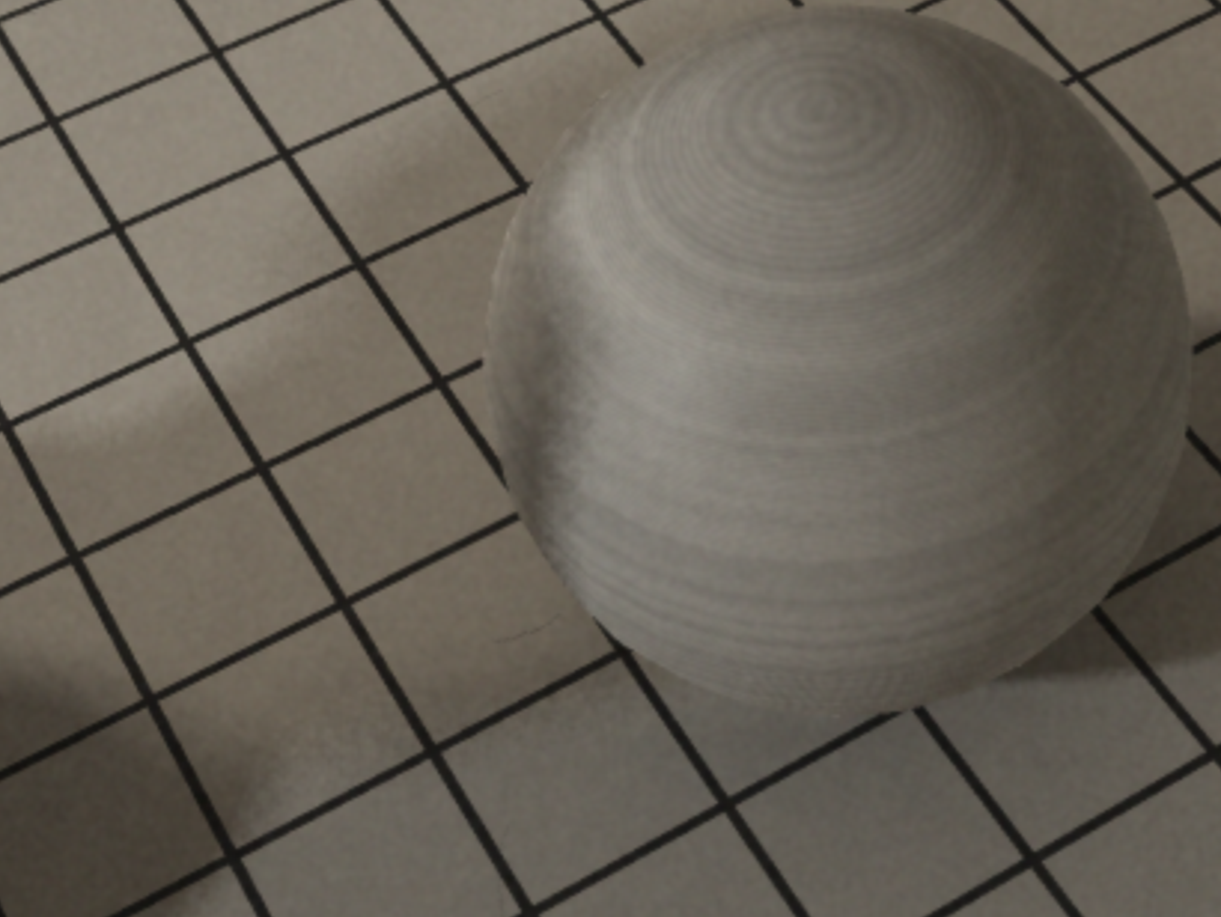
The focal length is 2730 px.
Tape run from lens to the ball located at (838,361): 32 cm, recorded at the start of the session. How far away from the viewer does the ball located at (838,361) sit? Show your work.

Distance from the camera = 32.0 cm, as given
Answer: 32.0 cm
